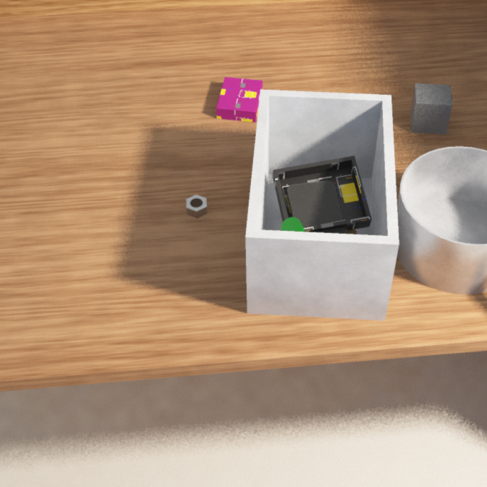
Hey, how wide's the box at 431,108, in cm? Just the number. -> 7
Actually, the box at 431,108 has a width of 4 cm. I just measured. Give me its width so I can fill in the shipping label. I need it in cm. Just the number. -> 4
